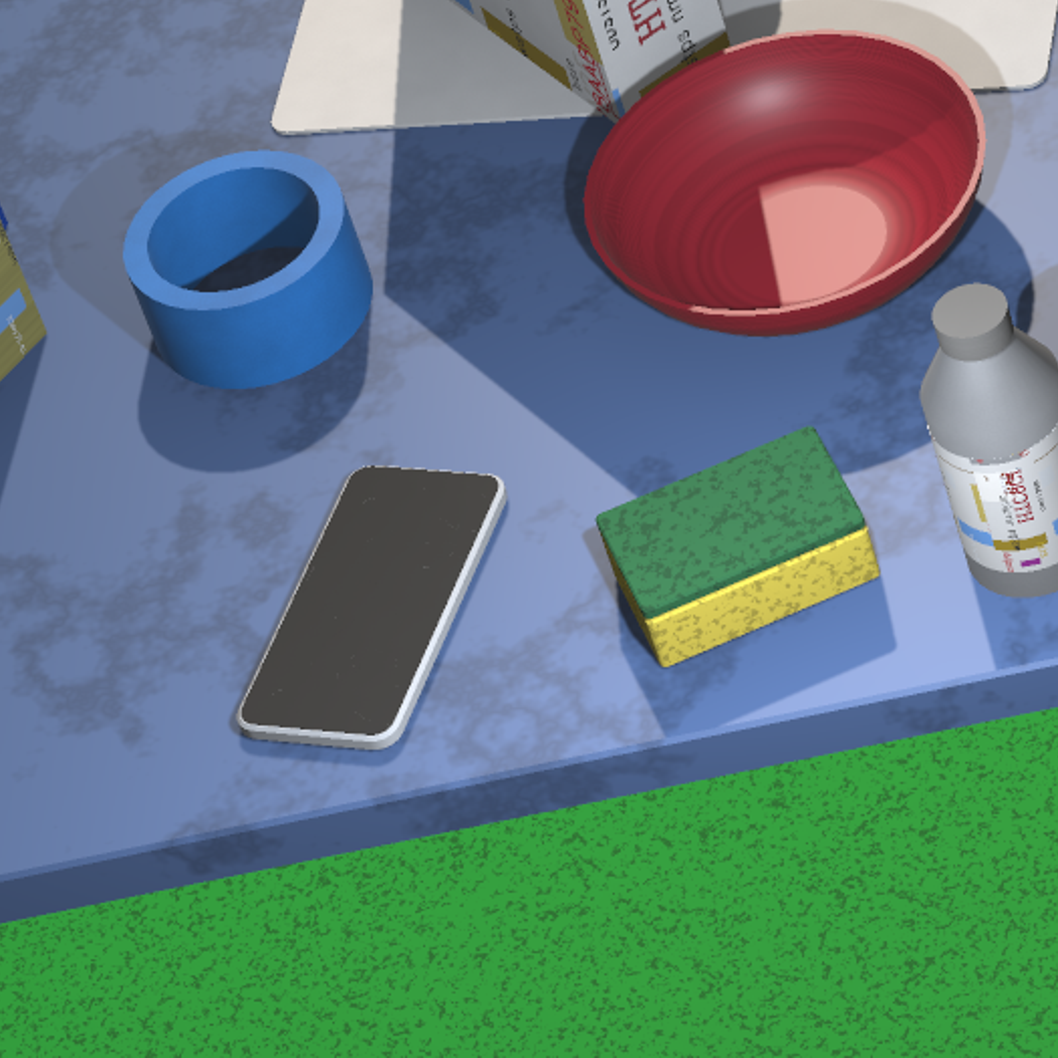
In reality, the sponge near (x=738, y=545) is 7 centimetres wide.
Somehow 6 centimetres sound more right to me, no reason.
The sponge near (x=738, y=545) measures 7 centimetres across.
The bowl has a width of 17 centimetres.
